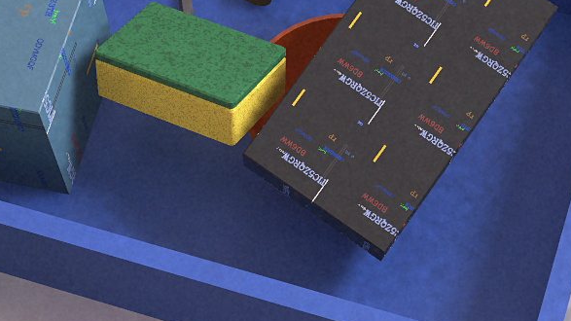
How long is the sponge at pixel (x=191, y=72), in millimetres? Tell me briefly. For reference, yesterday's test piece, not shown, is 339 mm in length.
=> Along its longest axis, the sponge at pixel (x=191, y=72) measures 108 mm.
